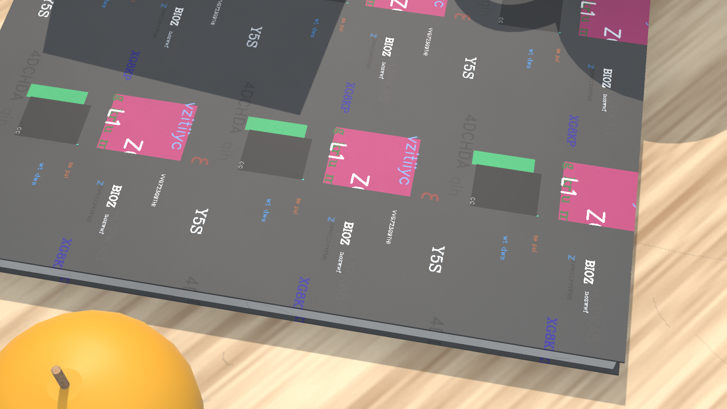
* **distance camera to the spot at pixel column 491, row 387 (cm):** 36.3
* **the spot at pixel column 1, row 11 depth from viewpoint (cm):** 44.4
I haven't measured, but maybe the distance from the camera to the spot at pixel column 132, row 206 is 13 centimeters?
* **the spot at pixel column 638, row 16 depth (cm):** 42.8
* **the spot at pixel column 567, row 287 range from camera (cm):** 36.9
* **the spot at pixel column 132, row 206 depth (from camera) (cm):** 38.5
